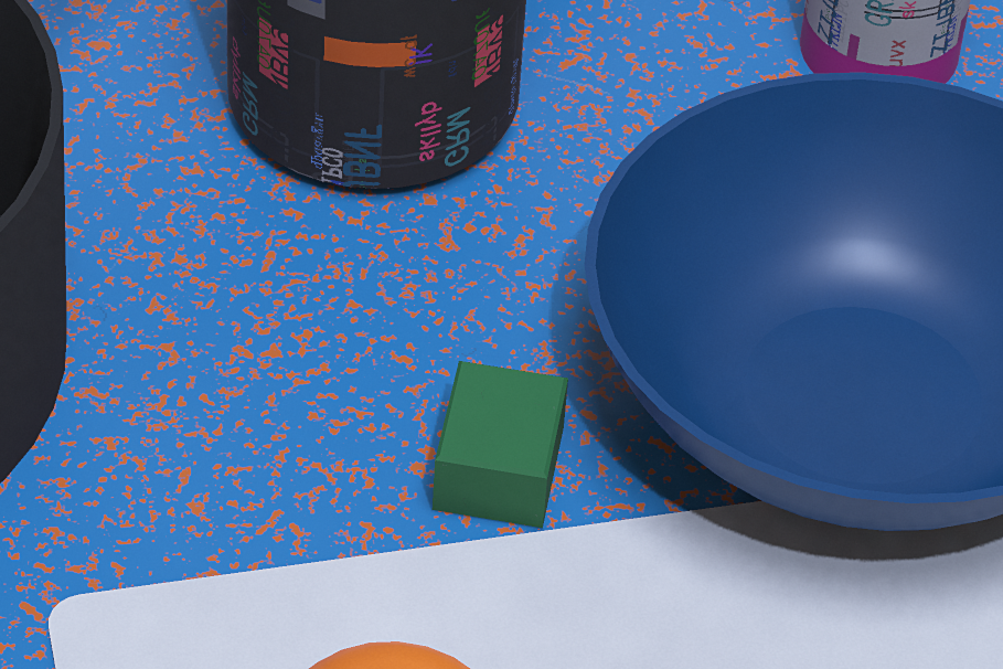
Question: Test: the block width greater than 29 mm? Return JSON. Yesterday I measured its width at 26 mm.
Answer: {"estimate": false}

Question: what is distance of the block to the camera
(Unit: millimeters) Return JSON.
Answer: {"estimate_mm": 785}

